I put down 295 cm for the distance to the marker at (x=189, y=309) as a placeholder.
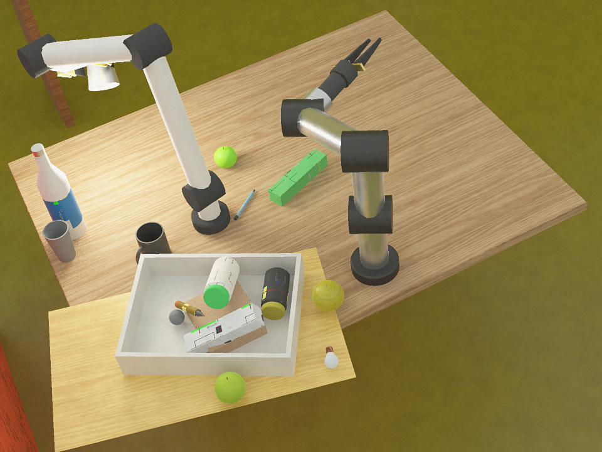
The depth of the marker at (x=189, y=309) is 221 cm.
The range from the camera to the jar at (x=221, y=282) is 218 cm.
